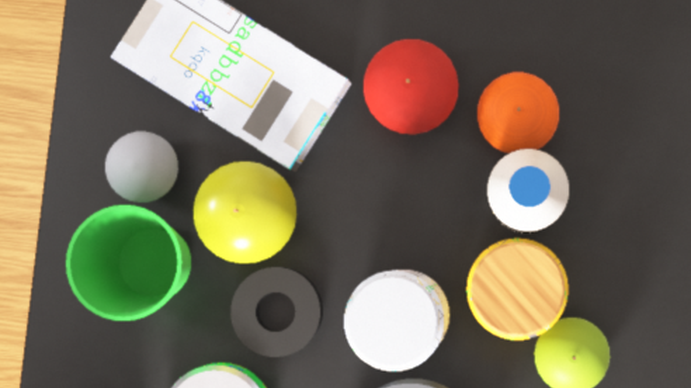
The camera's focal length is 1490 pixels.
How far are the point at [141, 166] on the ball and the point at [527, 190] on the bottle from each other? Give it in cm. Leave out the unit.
31.5

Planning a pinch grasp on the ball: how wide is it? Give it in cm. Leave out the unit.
5.5

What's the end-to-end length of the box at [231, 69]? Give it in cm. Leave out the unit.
17.5

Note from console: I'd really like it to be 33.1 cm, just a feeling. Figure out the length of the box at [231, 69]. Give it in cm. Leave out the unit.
17.5

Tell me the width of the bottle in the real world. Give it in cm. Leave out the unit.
5.9

